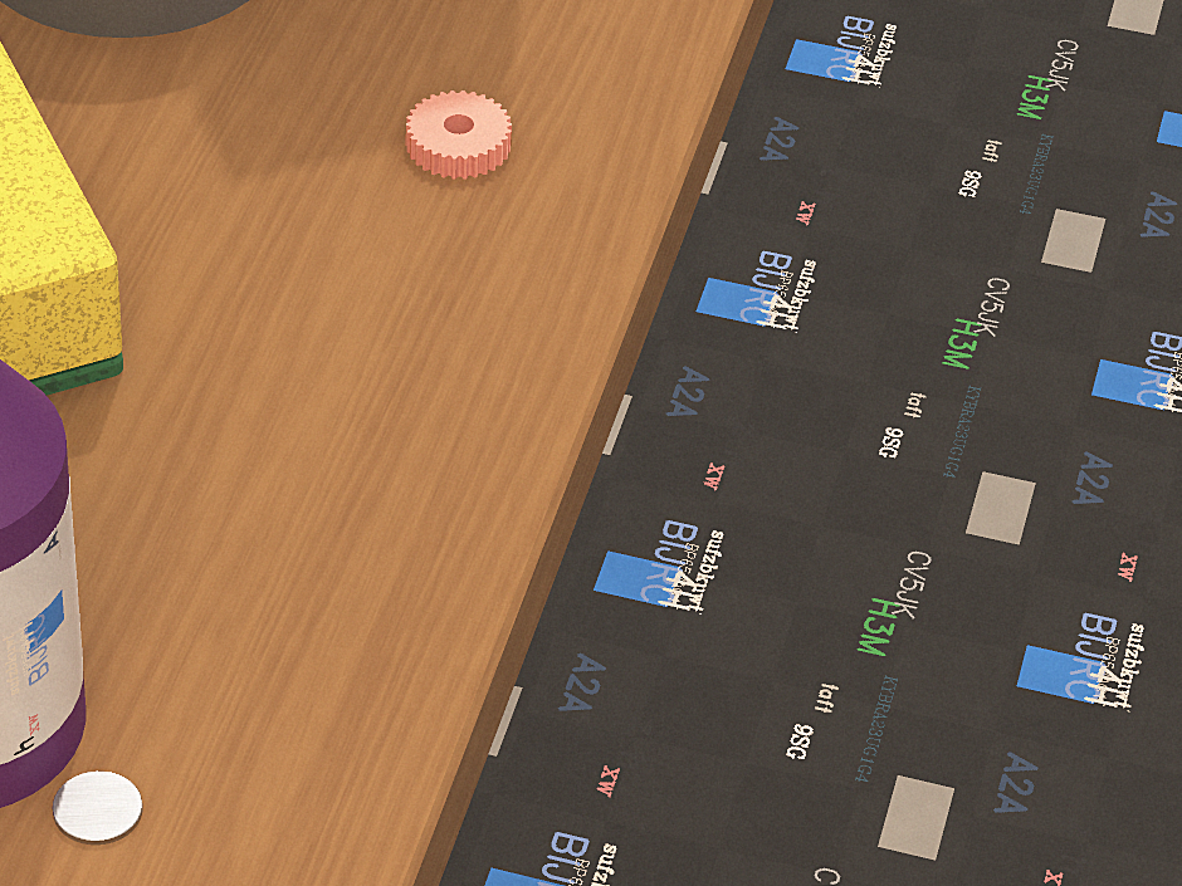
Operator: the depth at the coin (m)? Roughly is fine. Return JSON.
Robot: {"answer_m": 0.89}
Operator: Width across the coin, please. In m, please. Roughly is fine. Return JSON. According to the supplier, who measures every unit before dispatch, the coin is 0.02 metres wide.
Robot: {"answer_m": 0.02}
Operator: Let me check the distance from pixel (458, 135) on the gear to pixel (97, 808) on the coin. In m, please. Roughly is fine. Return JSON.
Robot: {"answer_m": 0.24}
